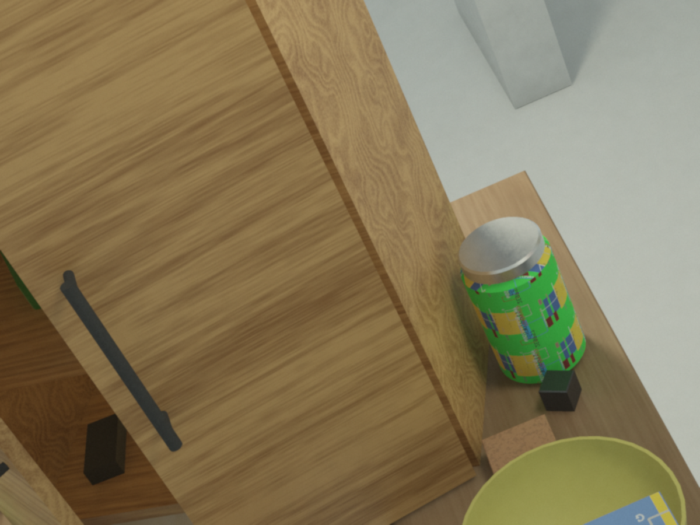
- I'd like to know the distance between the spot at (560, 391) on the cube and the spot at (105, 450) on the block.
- Approx. 47 cm
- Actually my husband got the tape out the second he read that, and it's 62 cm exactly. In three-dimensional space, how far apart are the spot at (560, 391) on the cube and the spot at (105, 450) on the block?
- 62 cm
